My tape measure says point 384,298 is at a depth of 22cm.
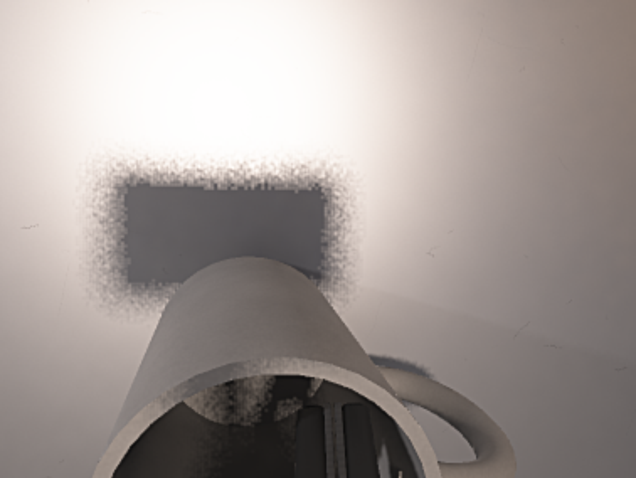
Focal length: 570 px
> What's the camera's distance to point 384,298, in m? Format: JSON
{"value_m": 0.22}
